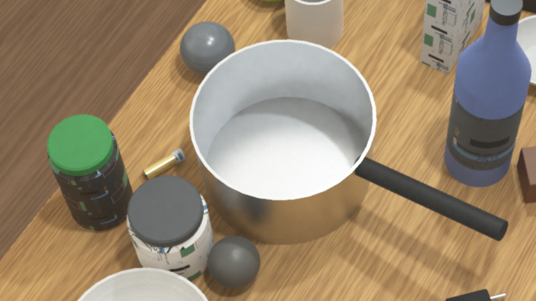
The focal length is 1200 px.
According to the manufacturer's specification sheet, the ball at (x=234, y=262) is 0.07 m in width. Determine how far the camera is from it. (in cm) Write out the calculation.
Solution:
Actual size ≈ 7.0 cm (your figure)
Endpoints: (209, 270), (258, 254)
Apparent size = √((258 - 209)² + (270 - 254)²) = 52 px
Depth = focal length · actual size / apparent size = 1200 · 7.0 / 52 = 161.5 cm
